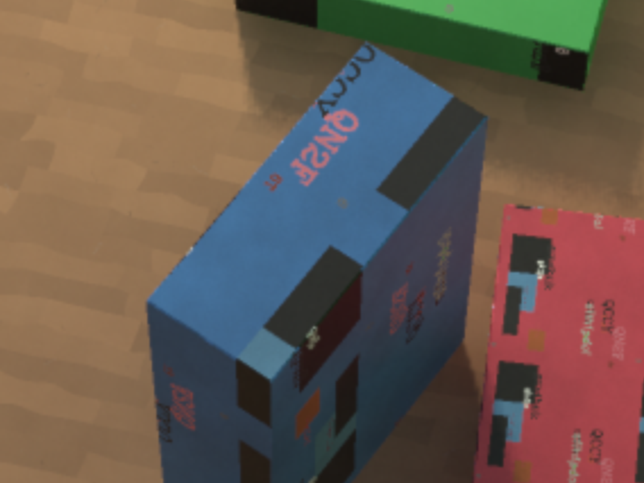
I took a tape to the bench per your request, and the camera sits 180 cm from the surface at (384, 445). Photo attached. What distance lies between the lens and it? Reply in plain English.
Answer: I'll go with the given 180 cm.
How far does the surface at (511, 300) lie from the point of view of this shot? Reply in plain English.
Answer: That's 179 cm.
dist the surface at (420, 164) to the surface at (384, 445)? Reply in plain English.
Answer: Straight line: 27 cm.
